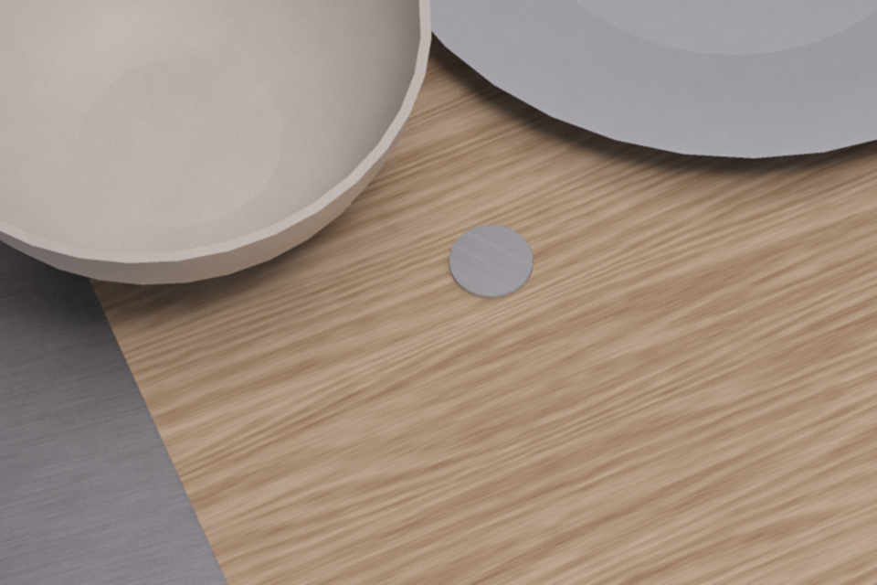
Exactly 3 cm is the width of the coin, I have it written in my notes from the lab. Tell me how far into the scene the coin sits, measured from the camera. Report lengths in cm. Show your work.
Actual span: about 3.0 cm (as stated)
Edge pixels: (449, 262), (533, 262)
Apparent span = 533 - 449 = 84 px
Focal length: about 2440 px
Depth = focal length * actual span / apparent span = 2440 * 3.0 / 84 = 87.1 cm
